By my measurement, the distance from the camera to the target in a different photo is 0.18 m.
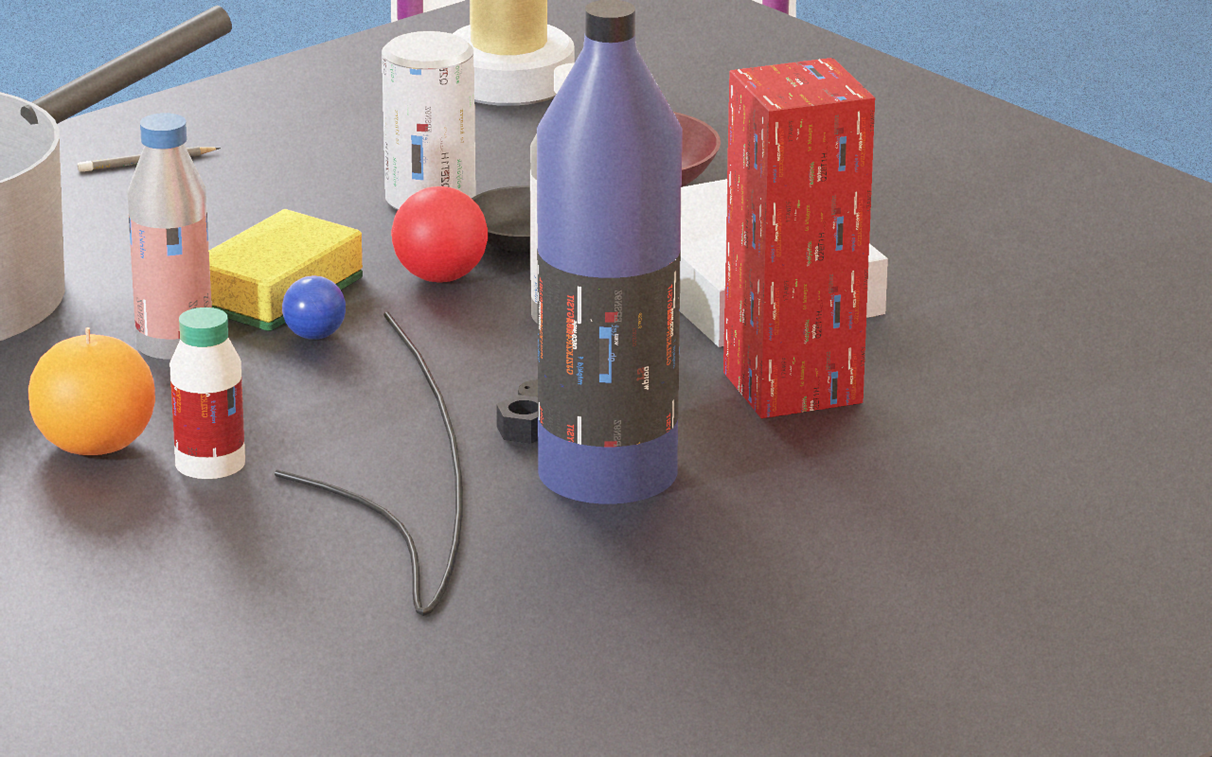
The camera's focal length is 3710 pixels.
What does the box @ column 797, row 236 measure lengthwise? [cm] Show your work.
Depth ≈ 239.2 cm
Endpoints: (795, 412), (802, 61)
Apparent size = sqrt((802 - 795)^2 + (412 - 61)^2) = 351 px
True size = depth * apparent size / focal length = 239.2 * 351 / 3710 = 22.6 cm
